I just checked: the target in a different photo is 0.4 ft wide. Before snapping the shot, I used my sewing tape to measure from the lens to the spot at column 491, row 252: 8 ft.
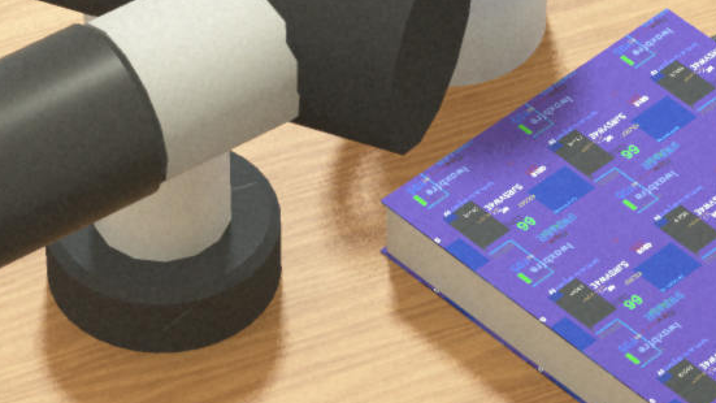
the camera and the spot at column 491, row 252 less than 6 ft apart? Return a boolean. false
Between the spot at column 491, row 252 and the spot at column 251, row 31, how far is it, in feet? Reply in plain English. The direct distance between the spot at column 251, row 31 and the spot at column 491, row 252 works out to 2 ft.
